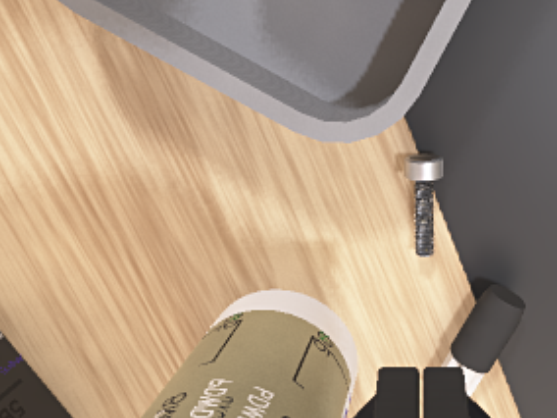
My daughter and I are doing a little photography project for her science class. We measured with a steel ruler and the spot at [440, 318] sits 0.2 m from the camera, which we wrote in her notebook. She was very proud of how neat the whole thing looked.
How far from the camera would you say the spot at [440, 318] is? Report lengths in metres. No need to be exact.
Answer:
0.2 m
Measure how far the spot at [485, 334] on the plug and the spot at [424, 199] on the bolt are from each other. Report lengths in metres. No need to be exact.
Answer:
0.05 m
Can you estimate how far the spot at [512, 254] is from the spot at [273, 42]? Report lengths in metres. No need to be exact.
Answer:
0.1 m
